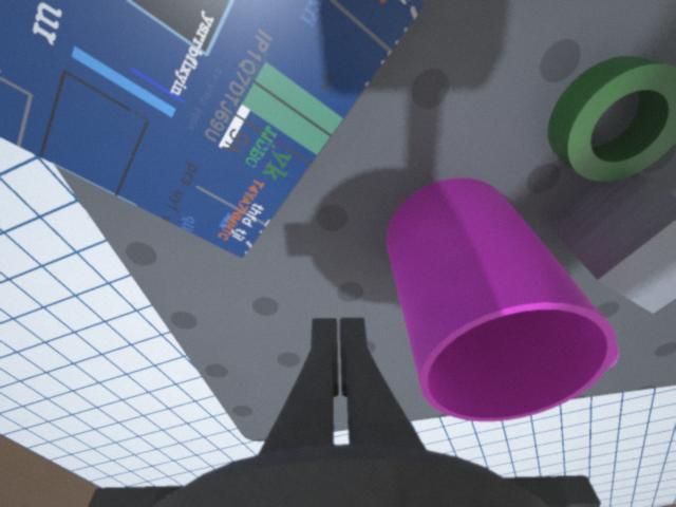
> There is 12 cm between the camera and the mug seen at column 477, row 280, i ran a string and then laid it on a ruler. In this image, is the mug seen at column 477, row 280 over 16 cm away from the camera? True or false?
false
